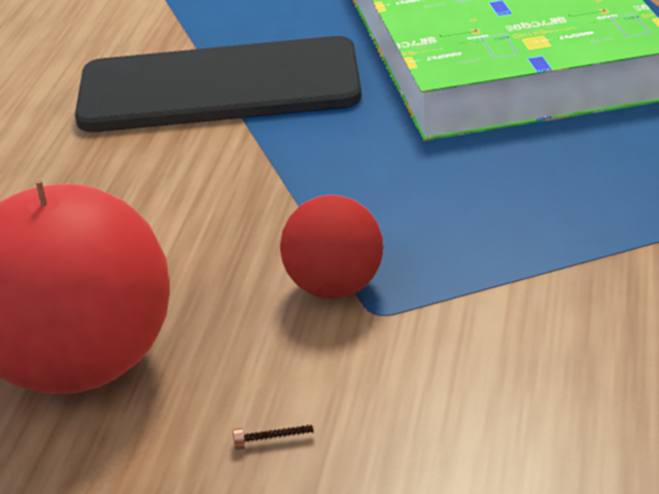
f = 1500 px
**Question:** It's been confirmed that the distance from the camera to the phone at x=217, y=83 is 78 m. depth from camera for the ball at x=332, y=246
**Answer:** Approximately 59.8 cm.

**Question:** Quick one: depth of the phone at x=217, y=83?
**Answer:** It looks closer to 77.7 cm, so I'd double-check that 78 m.

